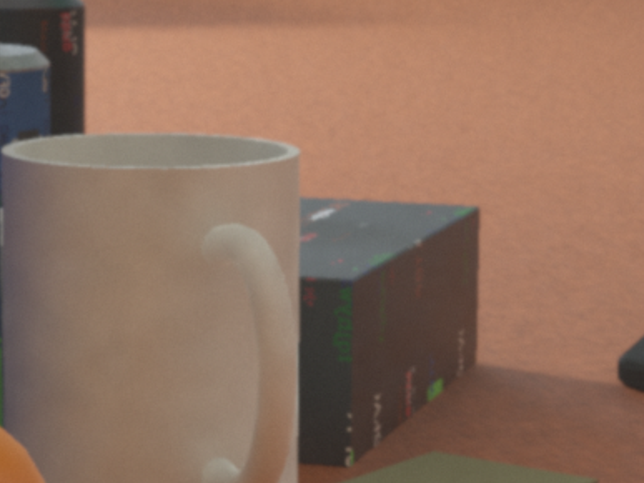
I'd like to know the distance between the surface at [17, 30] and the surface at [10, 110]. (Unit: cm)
11.3 centimetres
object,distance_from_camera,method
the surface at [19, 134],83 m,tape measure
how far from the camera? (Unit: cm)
83 m can't be right. It looks like about 83.3 centimetres.
